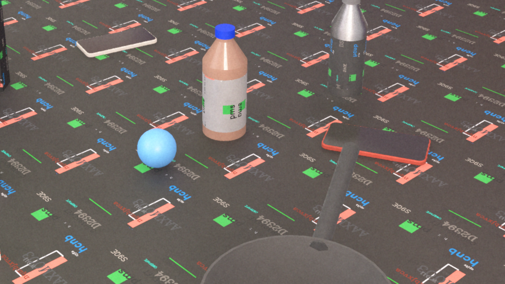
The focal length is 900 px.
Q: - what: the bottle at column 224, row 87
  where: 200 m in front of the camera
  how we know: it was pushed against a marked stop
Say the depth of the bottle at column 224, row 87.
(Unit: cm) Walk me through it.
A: 200 m can't be right, so I'll go by the picture.
Physical size ≈ 18.4 cm
Endpoints: (224, 24), (224, 140)
Size in pixels = 140 - 24 = 116 px
Depth = focal length * physical size / size in pixels = 900 * 18.4 / 116 = 142.8 cm
